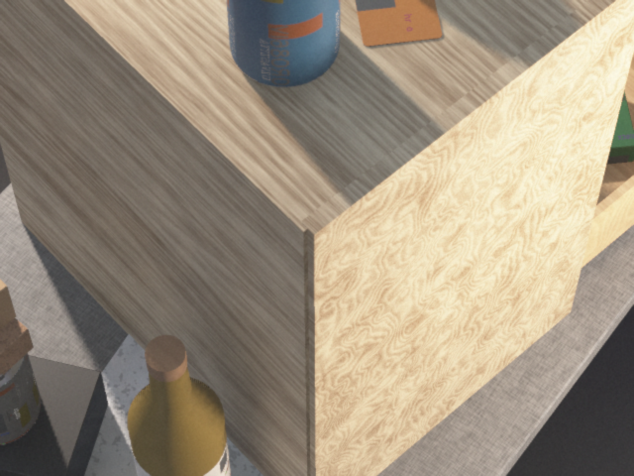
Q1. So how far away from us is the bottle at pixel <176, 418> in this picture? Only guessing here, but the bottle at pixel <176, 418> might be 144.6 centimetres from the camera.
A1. In camera coordinates, the bottle at pixel <176, 418> has a depth of 144.2 centimetres.

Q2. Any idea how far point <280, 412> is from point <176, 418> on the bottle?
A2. The distance from point <176, 418> on the bottle to point <280, 412> is 9.8 centimetres.

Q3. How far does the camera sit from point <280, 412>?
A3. The distance from the camera to point <280, 412> is 150.2 centimetres.

